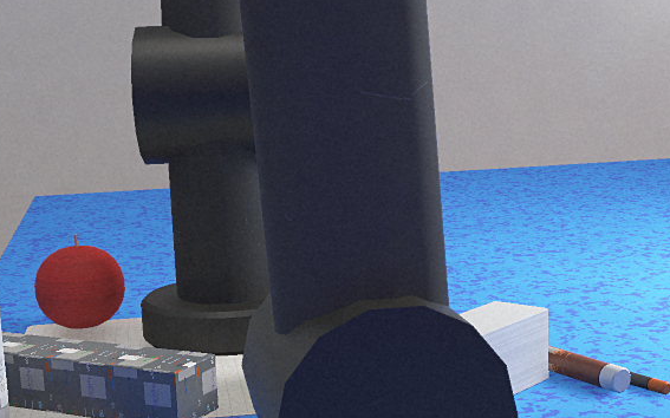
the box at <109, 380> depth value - 32.2 inches
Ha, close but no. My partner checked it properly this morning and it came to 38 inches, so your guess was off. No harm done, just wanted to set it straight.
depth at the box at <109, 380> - 38 inches
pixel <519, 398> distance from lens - 39.1 inches
